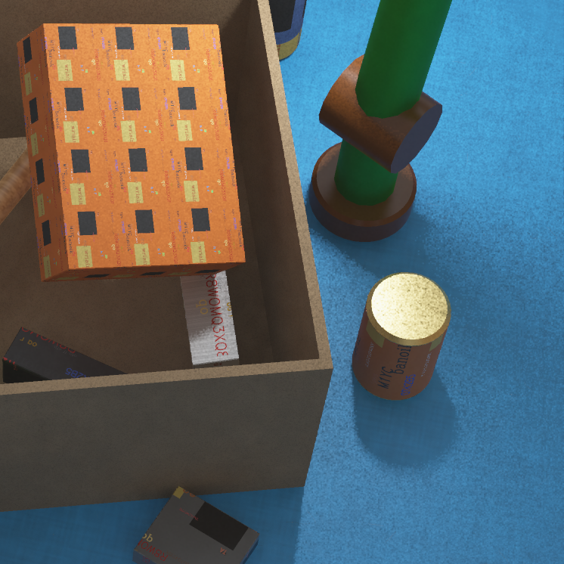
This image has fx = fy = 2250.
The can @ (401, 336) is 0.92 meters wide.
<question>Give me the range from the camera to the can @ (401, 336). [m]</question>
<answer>roughly 1.94 meters</answer>
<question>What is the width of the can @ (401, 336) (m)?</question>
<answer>That 0.92 meters doesn't fit this picture. I'd estimate 0.07 meters.</answer>
